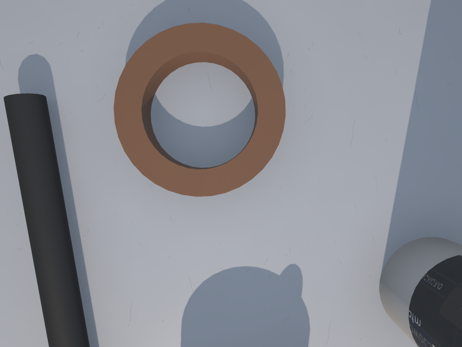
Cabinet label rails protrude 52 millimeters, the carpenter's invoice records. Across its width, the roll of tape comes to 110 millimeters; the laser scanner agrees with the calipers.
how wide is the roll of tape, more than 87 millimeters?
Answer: Yep.
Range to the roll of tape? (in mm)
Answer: 203 millimeters.
